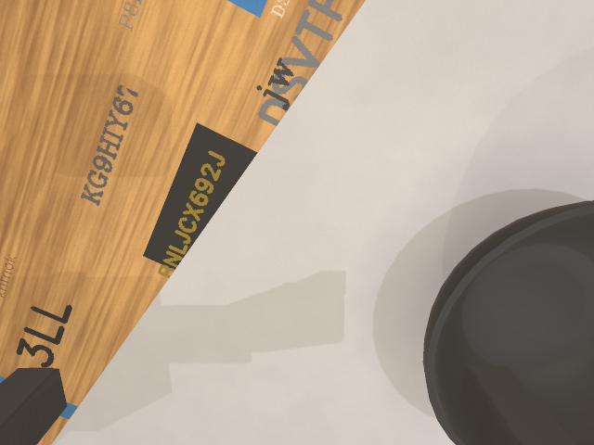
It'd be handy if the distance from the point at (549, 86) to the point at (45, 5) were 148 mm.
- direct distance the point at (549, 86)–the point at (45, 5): 206 mm
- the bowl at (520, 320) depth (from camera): 180 mm
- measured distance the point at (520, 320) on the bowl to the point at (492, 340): 16 mm
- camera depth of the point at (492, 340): 183 mm
